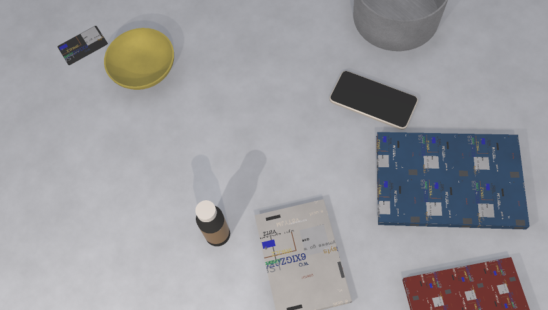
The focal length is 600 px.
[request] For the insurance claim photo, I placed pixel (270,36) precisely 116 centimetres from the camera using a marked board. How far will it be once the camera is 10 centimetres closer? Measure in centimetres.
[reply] That comes to 106 centimetres.
